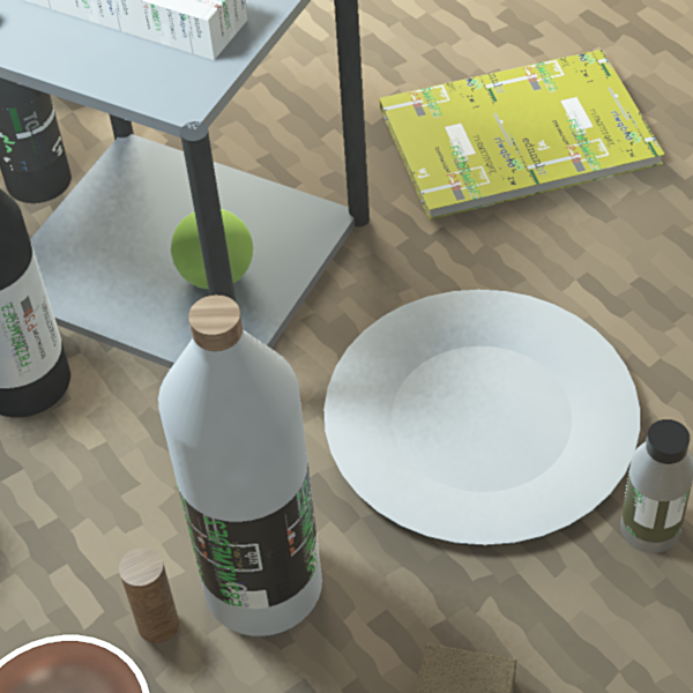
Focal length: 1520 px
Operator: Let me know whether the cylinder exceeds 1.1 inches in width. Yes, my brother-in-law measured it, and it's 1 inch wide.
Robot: No
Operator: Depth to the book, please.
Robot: 48.8 inches from the camera.
